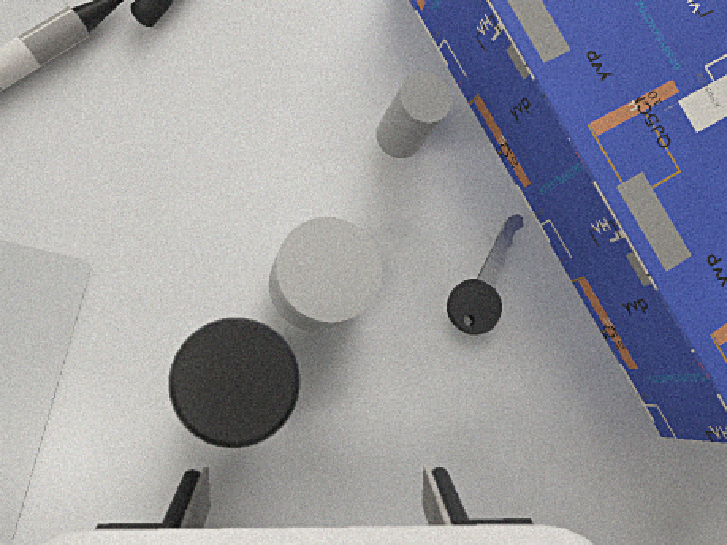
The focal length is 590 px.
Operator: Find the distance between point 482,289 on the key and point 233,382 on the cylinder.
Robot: Just about 0.115 m.
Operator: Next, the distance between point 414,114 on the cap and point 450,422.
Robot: I'd say 0.101 m.
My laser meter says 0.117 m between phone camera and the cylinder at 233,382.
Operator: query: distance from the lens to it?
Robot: The depth is 0.117 m.
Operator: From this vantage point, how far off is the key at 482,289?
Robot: 0.209 m.
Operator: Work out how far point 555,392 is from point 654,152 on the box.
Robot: I get 0.086 m.
